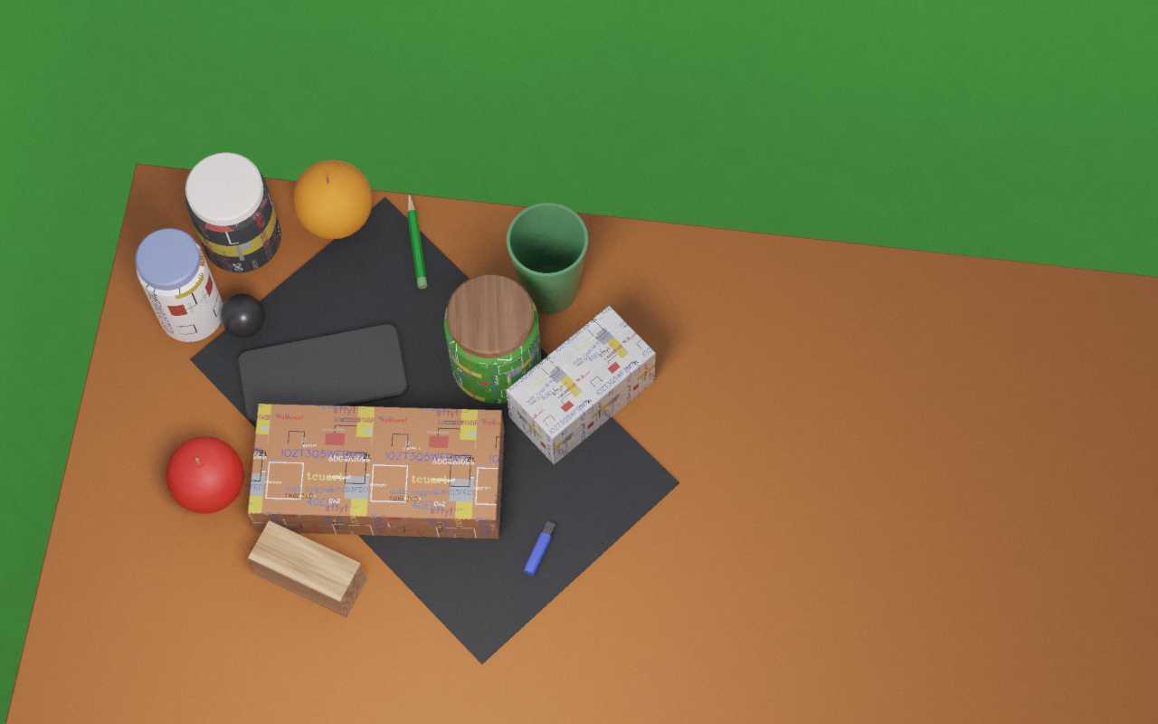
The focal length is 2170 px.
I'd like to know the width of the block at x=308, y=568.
roughly 0.05 m
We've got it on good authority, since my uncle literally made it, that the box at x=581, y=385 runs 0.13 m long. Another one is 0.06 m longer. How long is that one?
0.19 m
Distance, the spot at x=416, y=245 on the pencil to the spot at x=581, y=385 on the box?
roughly 0.23 m
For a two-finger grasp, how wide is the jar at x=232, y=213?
roughly 0.07 m
